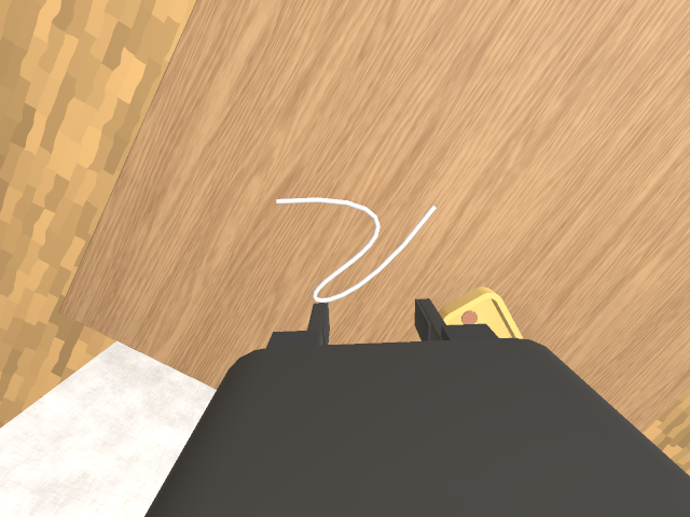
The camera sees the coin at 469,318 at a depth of 16.4 inches.
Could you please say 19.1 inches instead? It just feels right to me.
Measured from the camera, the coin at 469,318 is 16.4 inches away.
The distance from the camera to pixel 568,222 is 15.4 inches.
